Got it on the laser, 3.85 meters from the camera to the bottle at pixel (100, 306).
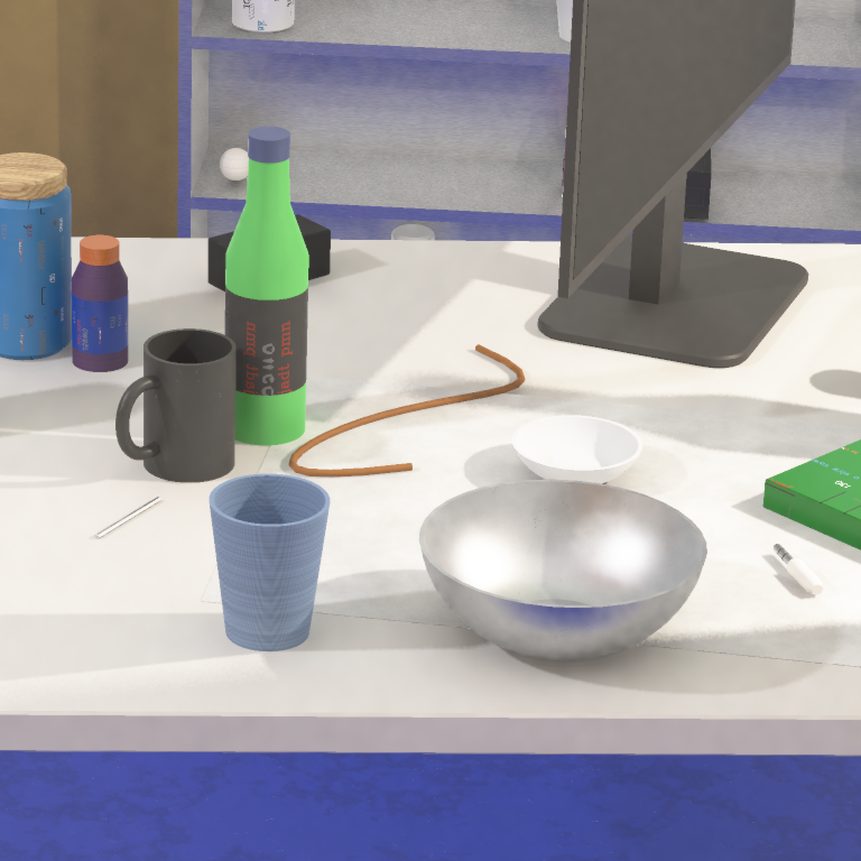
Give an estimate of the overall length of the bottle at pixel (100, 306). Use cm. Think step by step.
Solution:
Distance = 385.0 cm (as stated)
Opposite edges: (99, 235), (99, 371)
Size in the image = 371 - 235 = 136 px
Focal length ~ 3660 px
True size = distance * size in the image / focal length = 385.0 * 136 / 3660 = 14.3 cm
